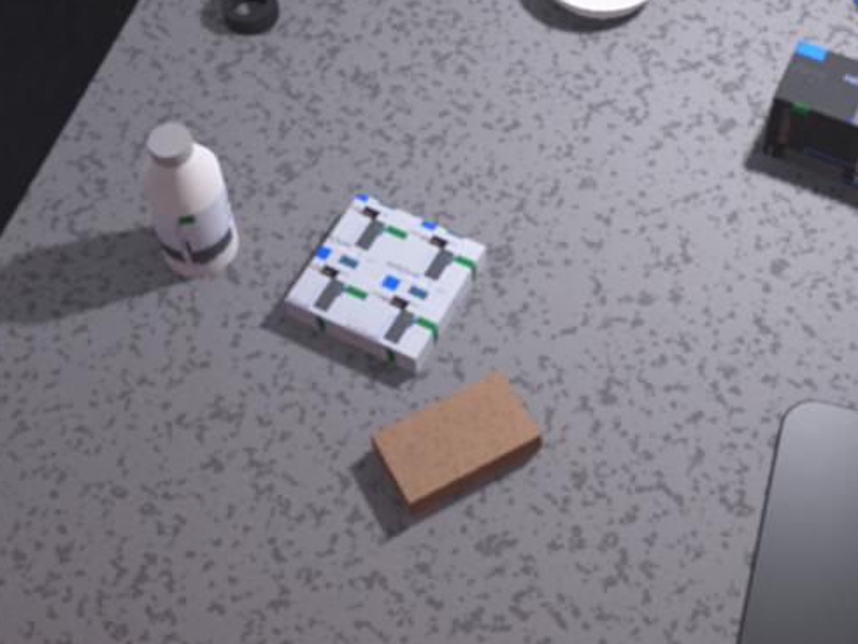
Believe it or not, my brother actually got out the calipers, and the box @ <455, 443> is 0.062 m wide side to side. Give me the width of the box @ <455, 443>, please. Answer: 0.062 m
